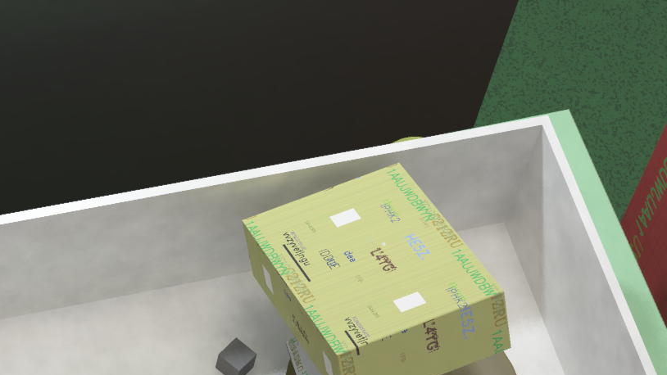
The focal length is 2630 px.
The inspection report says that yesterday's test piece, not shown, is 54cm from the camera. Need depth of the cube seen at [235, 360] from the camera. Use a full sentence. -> The camera is separated from the cube seen at [235, 360] by 239cm.
